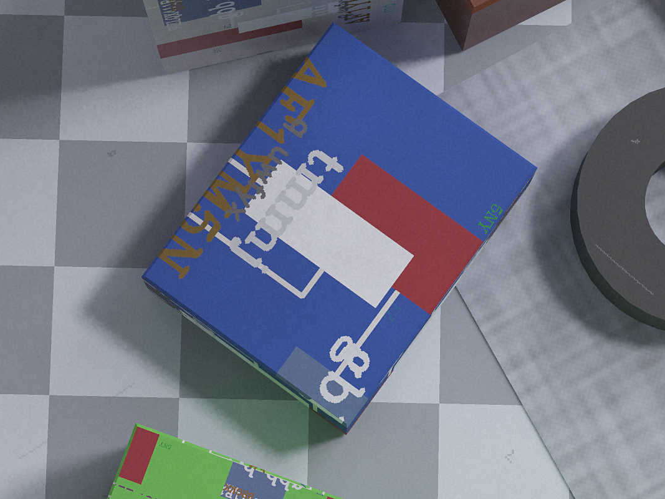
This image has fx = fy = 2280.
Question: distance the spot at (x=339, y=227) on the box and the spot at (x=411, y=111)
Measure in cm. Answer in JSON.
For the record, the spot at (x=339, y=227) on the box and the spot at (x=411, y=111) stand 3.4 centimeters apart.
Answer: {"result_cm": 3.4}

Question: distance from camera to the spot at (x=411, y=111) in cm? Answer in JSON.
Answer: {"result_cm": 56.3}

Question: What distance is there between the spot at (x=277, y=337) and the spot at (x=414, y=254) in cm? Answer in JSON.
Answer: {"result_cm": 3.9}

